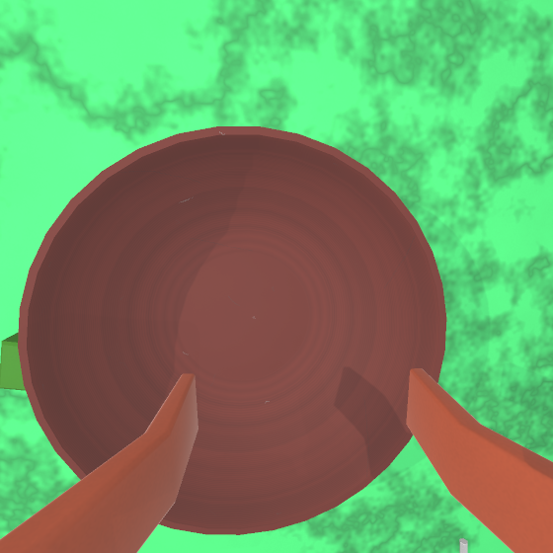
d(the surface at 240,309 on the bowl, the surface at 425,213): 0.116 meters
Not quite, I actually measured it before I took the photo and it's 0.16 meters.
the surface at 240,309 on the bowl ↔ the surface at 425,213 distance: 0.16 meters
